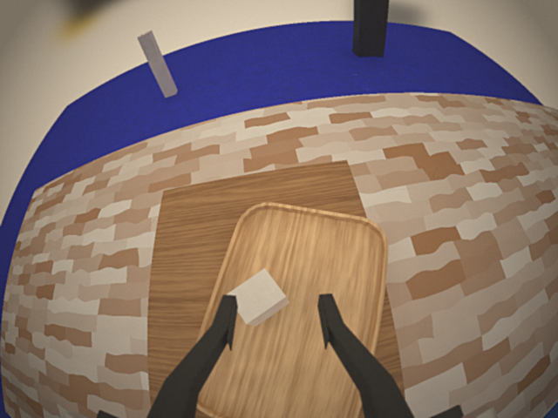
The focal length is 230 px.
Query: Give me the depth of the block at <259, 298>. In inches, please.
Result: around 7.1 inches
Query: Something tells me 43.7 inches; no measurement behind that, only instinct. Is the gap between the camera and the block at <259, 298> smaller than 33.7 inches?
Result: yes
